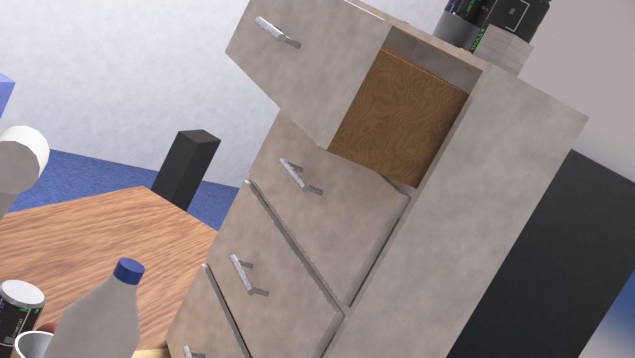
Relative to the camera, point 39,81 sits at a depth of 161.9 inches.
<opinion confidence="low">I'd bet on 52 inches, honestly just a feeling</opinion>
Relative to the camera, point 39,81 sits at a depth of 161.9 inches.
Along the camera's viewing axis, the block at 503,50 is 36.3 inches out.
